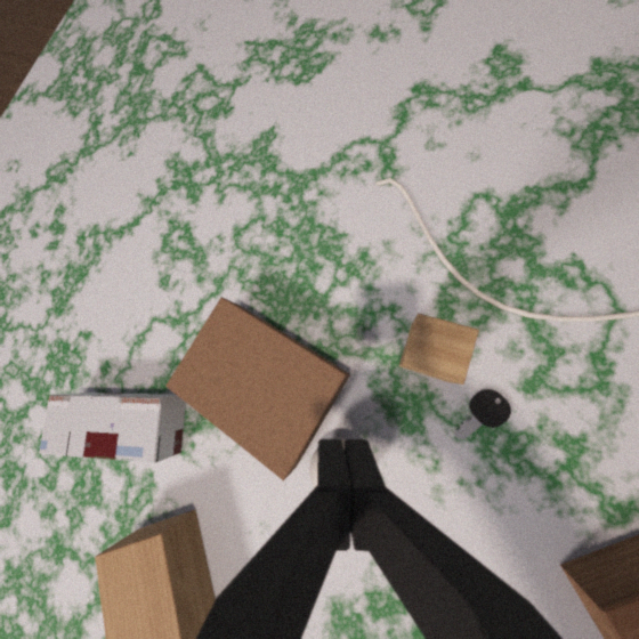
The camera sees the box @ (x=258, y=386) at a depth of 202 millimeters.
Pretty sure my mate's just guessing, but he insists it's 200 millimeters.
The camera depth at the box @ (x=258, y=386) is 202 millimeters.
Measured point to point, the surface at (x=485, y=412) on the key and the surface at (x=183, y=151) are 371 millimeters apart.
